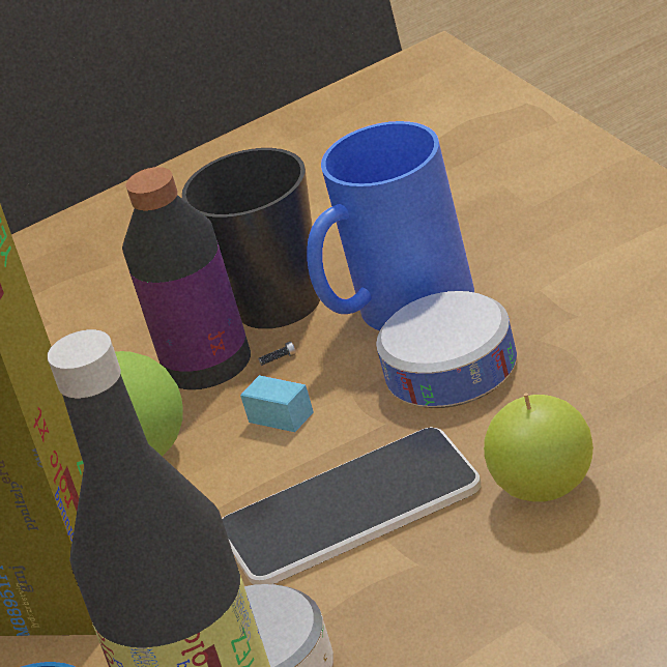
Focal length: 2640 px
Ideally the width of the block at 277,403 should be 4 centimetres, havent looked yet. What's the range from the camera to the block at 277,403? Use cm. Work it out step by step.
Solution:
Physical size ≈ 3.0 cm
Endpoints: (272, 427), (281, 381)
Size in the image = √((281 - 272)² + (427 - 381)²) = 47 px
Distance from the camera = focal length × physical size / size in the image = 2640 × 3.0 / 47 = 168.5 cm
